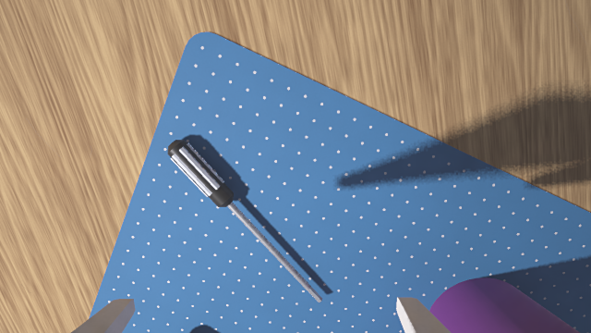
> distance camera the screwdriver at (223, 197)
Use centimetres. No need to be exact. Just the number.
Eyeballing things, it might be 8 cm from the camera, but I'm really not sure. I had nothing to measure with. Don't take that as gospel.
16
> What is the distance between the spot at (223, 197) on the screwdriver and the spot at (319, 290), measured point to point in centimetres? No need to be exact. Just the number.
8
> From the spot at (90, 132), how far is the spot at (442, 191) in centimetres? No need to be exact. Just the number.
18
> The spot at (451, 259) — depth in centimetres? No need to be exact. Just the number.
18
